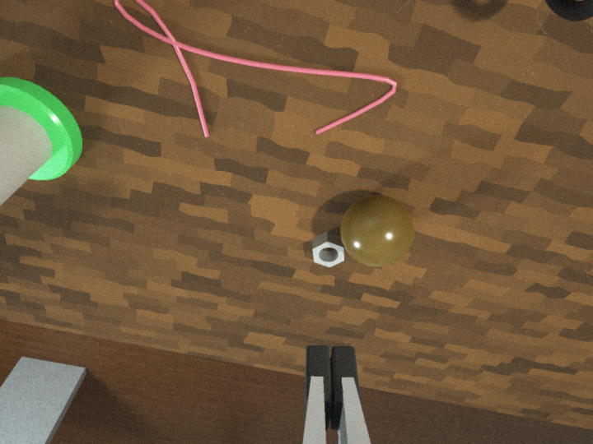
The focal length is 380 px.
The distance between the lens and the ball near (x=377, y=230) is 32 centimeters.
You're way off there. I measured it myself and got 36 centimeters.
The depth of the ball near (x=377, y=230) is 36 centimeters.
